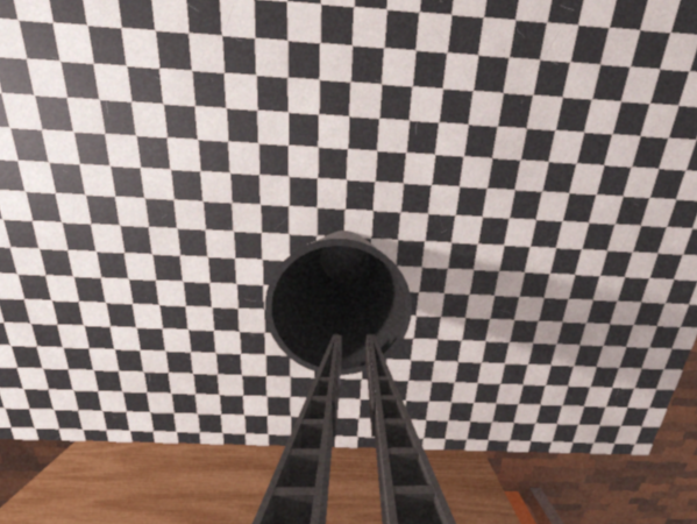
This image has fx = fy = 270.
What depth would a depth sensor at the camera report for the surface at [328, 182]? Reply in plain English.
The surface at [328, 182] is at a depth of 211 mm.
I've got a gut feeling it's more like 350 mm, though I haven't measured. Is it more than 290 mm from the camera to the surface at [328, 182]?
no
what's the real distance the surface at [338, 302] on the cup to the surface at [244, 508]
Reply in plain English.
The direct distance between the surface at [338, 302] on the cup and the surface at [244, 508] works out to 548 mm.
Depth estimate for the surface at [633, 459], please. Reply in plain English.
The distance from the camera to the surface at [633, 459] is 1075 mm.
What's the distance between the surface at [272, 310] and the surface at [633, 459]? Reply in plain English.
The surface at [272, 310] and the surface at [633, 459] are 1757 mm apart.
